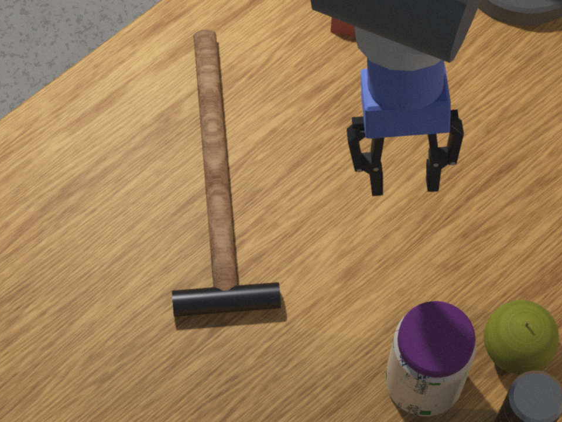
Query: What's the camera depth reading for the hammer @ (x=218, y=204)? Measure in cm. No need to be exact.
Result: 176 cm.
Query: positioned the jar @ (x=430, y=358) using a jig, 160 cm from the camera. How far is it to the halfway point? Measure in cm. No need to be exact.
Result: 80 cm.
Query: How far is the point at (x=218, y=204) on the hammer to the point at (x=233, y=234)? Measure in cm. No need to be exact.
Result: 4 cm.
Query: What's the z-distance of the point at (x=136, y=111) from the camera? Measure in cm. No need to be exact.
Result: 185 cm.
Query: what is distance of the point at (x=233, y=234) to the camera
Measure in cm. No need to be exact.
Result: 180 cm.
